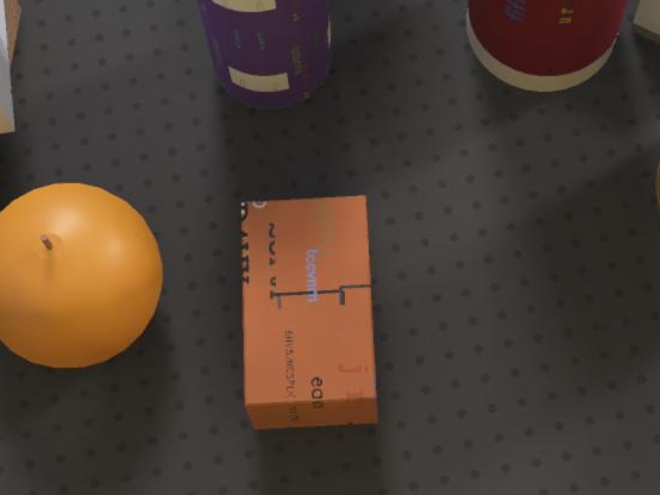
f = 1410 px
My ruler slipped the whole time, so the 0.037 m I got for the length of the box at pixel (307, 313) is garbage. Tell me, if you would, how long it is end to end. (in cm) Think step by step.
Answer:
Depth ≈ 56.0 cm
Edge pixels: (300, 199), (312, 424)
Size in pixels = √((312 - 300)² + (424 - 199)²) = 225 px
Physical size = depth · size in pixels / focal length = 56.0 · 225 / 1410 = 8.9 cm
